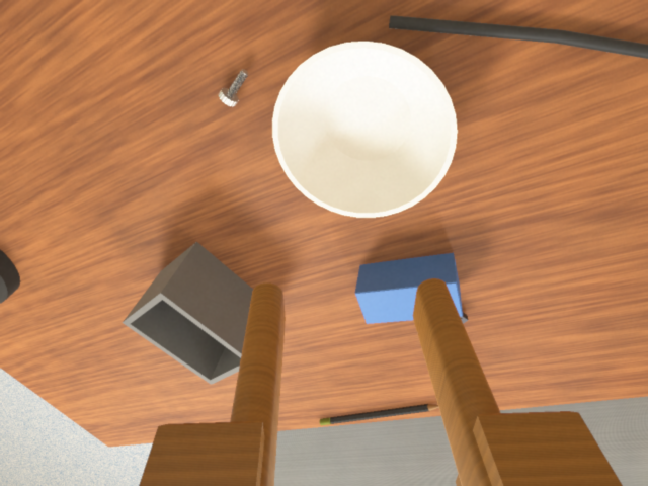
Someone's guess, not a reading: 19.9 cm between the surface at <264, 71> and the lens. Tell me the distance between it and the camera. 24.7 cm
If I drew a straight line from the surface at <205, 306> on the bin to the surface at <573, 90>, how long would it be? 27.9 cm
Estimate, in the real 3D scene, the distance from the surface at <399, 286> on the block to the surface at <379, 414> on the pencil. 21.3 cm
